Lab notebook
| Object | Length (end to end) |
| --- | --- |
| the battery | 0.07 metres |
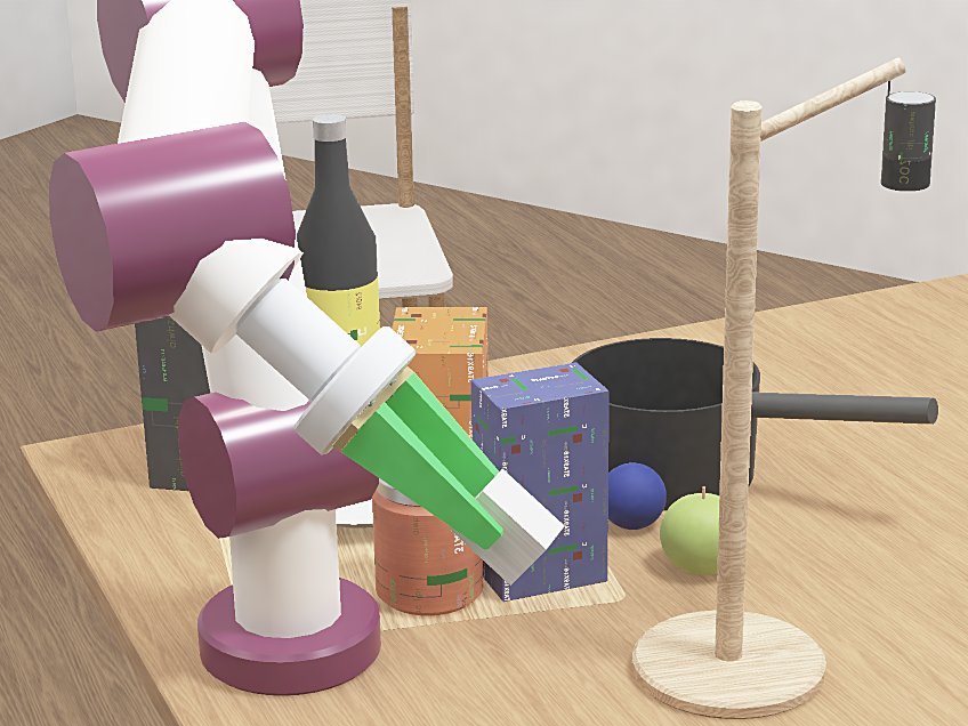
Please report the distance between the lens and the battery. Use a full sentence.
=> The scene depth at the battery is 1.53 metres.
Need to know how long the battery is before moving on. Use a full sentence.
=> The span of the battery along its longest direction is 0.07 metres.
